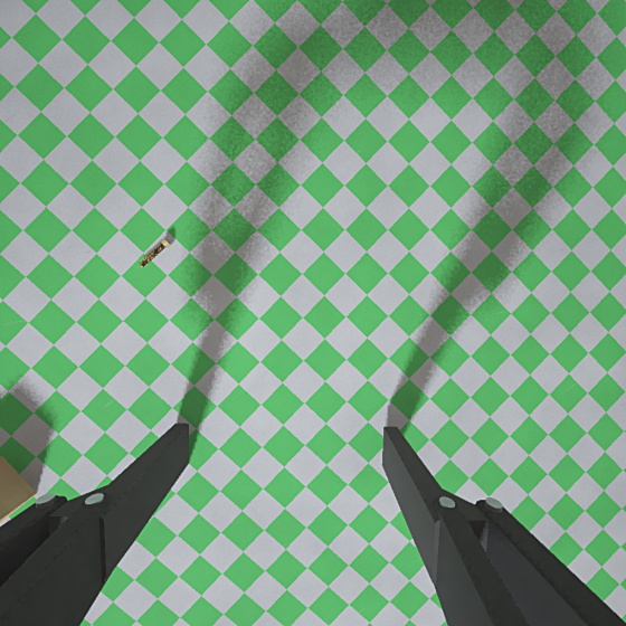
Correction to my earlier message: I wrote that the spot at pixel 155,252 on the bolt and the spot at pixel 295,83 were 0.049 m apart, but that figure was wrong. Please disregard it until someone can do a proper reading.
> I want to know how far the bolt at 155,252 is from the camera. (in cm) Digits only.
13.6
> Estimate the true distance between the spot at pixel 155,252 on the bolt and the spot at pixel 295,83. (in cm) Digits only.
11
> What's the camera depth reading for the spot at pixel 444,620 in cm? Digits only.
15.6
